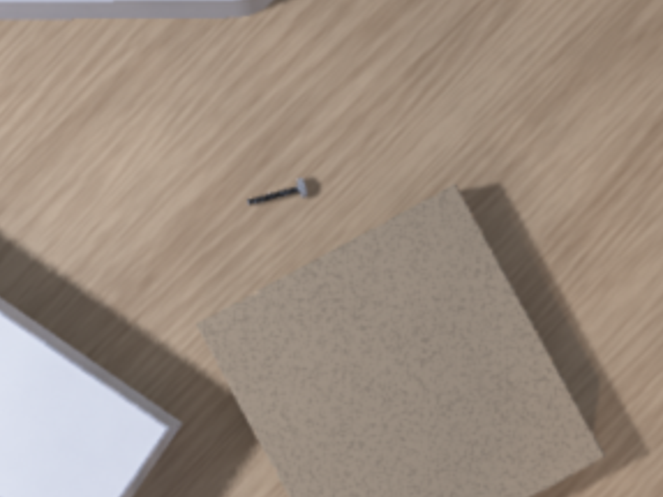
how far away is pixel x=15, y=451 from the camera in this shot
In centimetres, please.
Somewhere near 37.8 cm.

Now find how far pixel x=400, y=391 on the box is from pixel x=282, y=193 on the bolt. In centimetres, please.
I get 8.1 cm.

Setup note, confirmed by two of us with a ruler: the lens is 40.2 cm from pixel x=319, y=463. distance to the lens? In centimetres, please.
40.2 cm, as you mentioned.

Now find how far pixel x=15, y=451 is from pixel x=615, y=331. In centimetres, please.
It comes to 20.9 cm.

